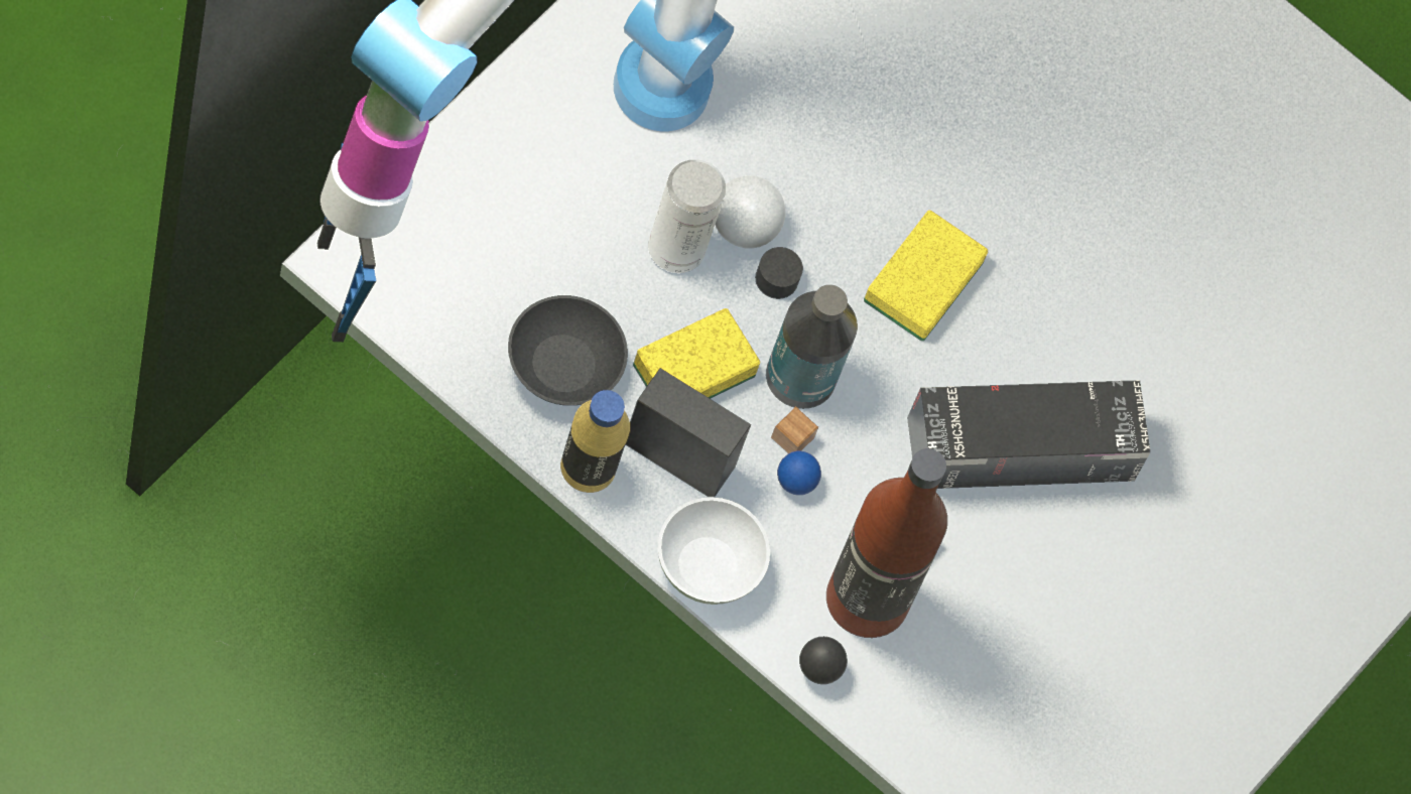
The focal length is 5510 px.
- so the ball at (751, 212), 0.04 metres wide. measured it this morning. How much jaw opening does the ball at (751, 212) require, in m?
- 0.04 metres
